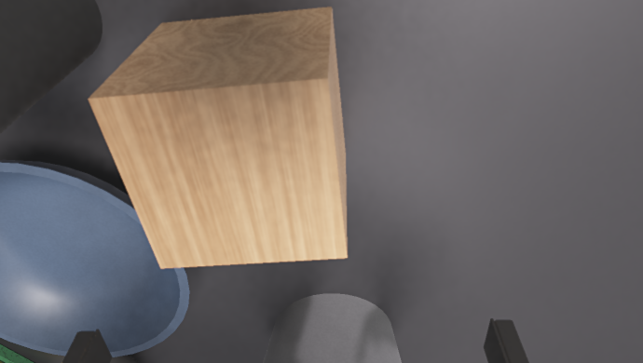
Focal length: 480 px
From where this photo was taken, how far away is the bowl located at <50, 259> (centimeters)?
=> 17.2 cm.
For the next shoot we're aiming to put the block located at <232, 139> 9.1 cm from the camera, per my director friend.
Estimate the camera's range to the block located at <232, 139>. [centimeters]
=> 9.3 cm.
